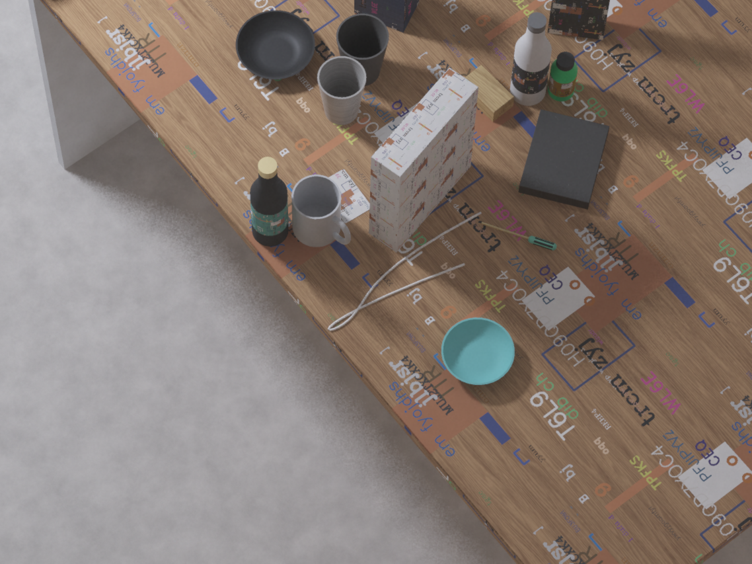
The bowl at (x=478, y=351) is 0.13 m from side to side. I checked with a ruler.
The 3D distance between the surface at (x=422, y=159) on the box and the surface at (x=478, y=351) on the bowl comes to 0.38 m.
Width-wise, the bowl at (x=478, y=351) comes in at 0.13 m.
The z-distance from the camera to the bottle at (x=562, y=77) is 5.18 m.
